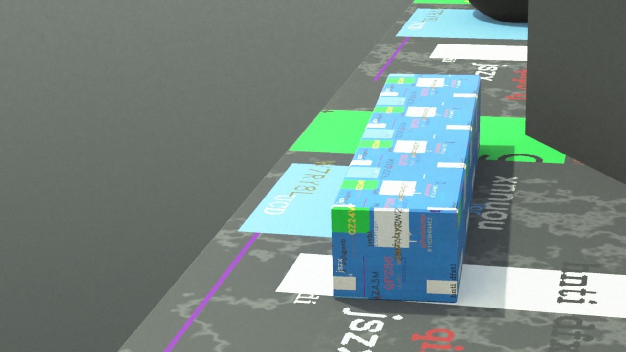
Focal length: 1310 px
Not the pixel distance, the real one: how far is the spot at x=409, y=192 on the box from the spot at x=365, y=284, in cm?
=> around 3.7 centimetres
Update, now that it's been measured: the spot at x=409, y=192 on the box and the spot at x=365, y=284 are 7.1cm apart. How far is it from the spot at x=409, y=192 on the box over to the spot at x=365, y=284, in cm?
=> 7.1 centimetres
